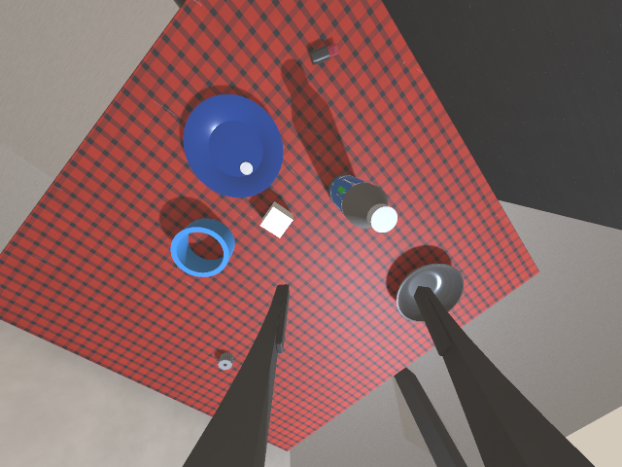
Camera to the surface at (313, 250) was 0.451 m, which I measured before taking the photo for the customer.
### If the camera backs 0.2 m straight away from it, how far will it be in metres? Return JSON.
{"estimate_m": 0.651}

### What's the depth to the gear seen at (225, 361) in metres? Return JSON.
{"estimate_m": 0.505}

